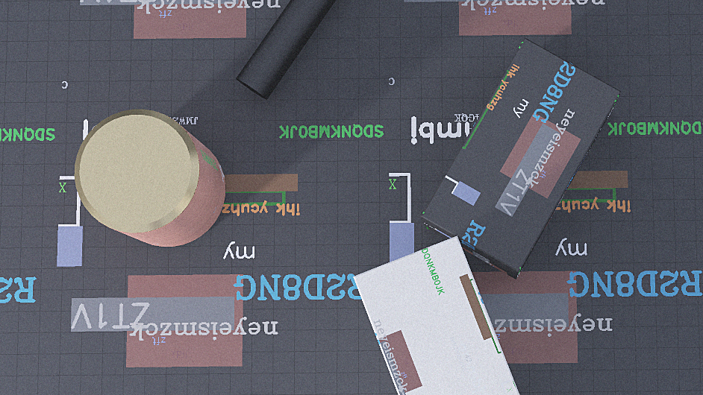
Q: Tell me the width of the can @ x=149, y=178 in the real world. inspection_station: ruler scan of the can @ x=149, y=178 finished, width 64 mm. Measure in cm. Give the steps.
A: Real size ≈ 6.4 cm (given)
So the width is 6.4 cm.
